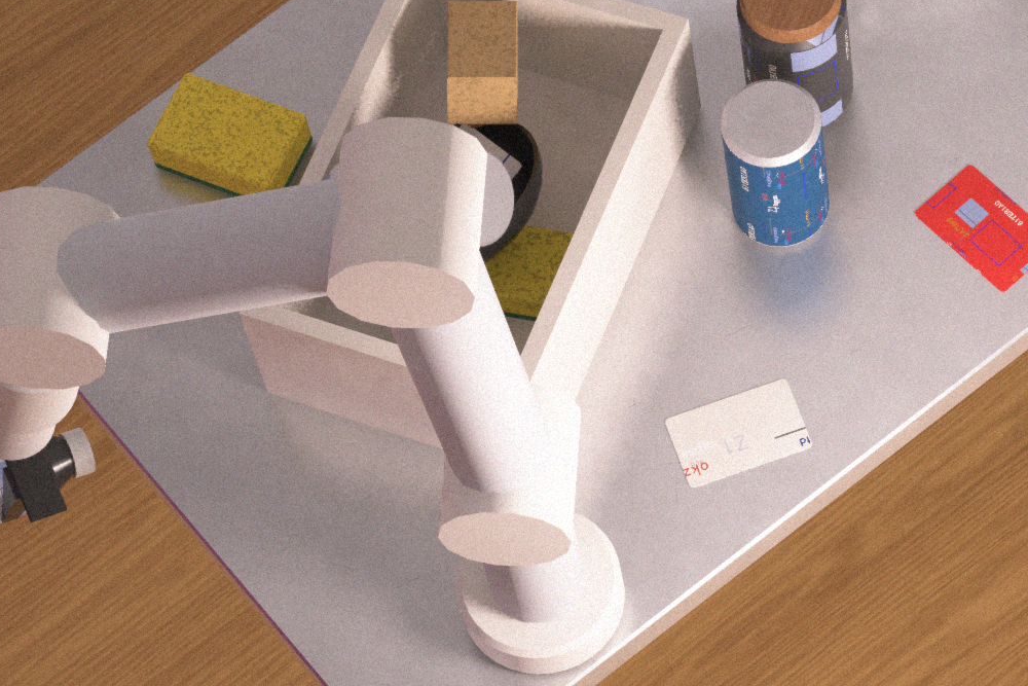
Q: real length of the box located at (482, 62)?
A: 0.08 metres.
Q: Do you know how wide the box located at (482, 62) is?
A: 0.05 metres.
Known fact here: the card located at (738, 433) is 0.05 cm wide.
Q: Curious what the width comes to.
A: 0.05 cm can't be right. It looks like about 0.05 metres.
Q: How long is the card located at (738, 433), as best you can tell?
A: 0.08 metres.
